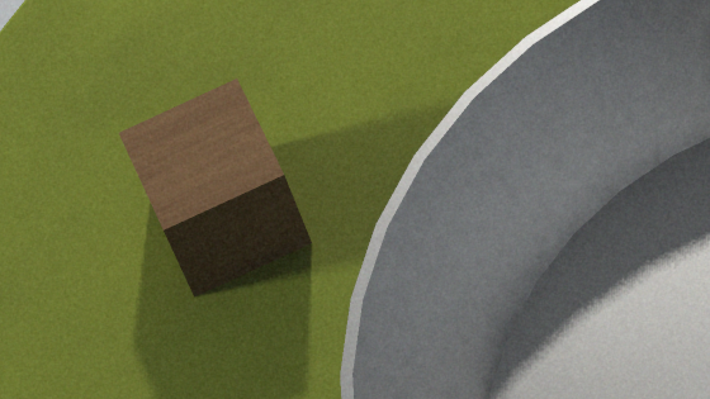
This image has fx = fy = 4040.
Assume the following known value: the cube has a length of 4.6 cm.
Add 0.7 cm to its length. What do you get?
5.3 cm
